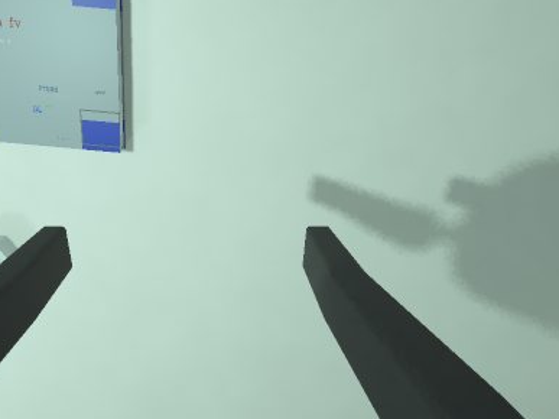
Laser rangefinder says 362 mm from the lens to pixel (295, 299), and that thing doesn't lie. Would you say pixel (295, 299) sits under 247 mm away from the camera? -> no
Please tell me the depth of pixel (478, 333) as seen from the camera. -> 402 mm
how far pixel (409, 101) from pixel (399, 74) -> 23 mm
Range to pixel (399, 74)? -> 284 mm
